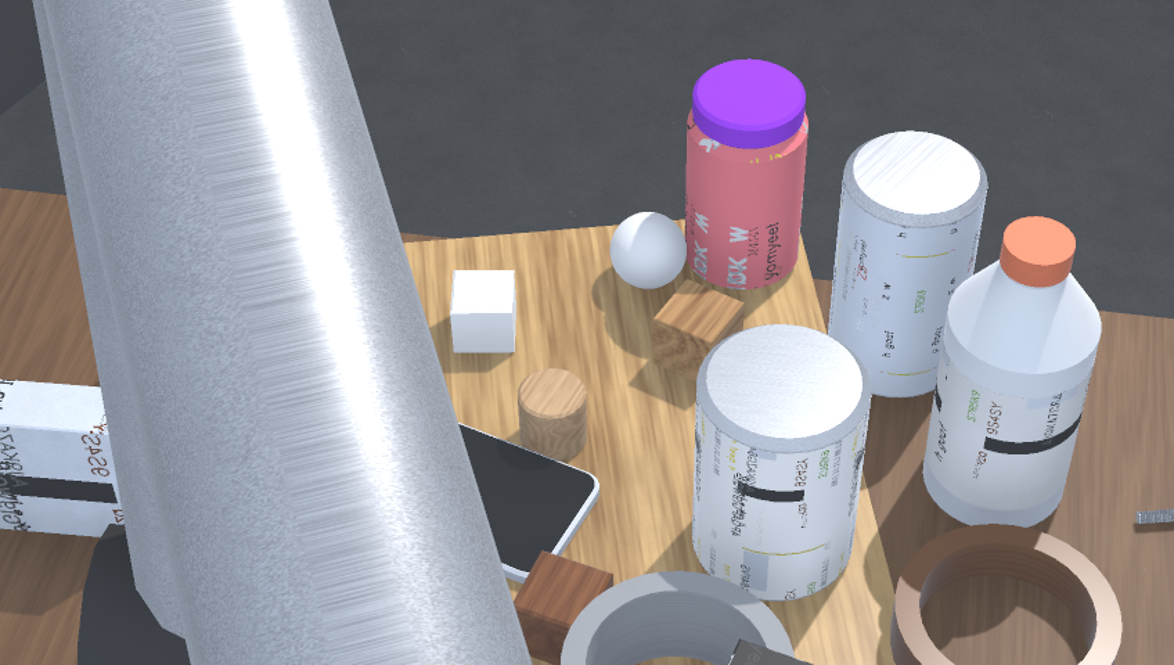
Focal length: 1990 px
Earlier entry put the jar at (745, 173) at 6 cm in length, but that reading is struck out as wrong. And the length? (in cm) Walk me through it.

Depth ≈ 100.6 cm
Edge pixels: (743, 289), (749, 60)
Span in the image = √((749 − 743)² + (289 − 60)²) = 229 px
True span = depth × span in the image / focal length = 100.6 × 229 / 1990 = 11.6 cm
